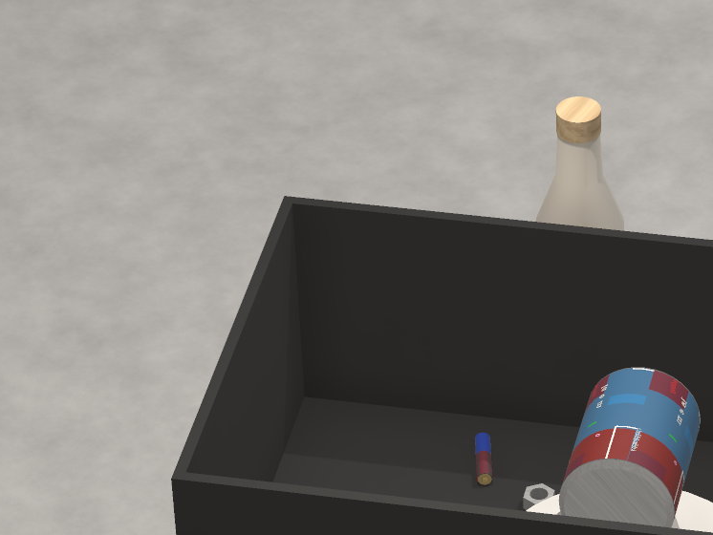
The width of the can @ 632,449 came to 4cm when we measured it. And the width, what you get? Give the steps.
Actual span = 4.0 cm (given)
Answer: 4.0 cm
